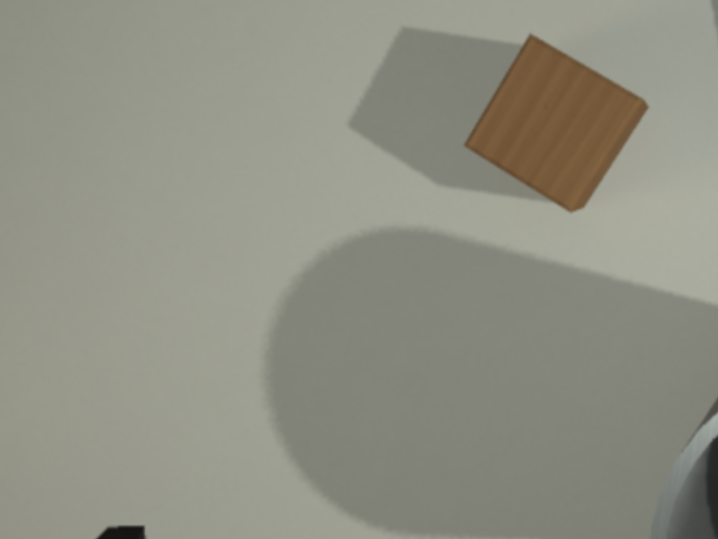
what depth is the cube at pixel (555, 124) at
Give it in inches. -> About 9 inches from the camera.
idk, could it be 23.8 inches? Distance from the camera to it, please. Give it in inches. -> 9 inches.
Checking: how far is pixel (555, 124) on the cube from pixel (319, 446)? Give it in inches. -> Roughly 5.3 inches.
